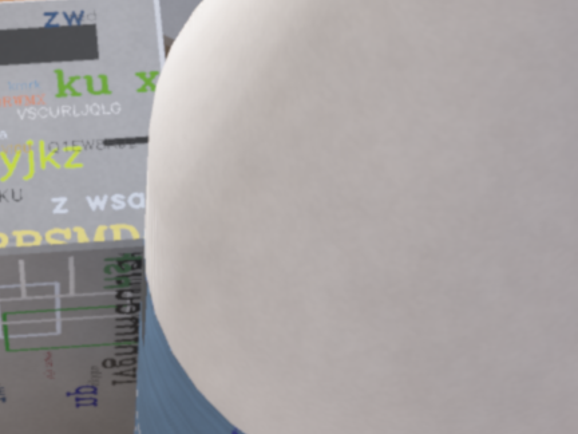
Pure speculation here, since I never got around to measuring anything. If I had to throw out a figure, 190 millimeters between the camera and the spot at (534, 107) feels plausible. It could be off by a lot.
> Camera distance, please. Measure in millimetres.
166 millimeters.
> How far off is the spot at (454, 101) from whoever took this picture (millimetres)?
166 millimeters.
